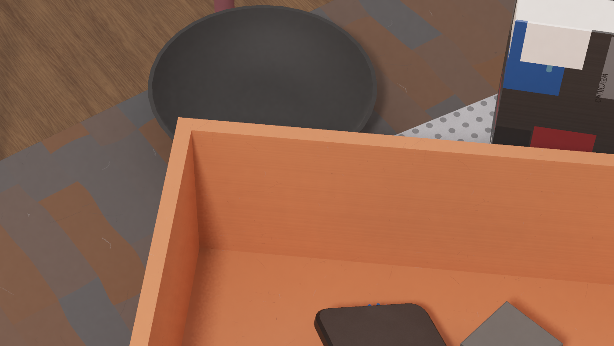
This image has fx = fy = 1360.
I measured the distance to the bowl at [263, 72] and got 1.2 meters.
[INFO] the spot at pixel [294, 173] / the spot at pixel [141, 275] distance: 0.16 meters
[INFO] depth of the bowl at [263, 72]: 1.2 meters
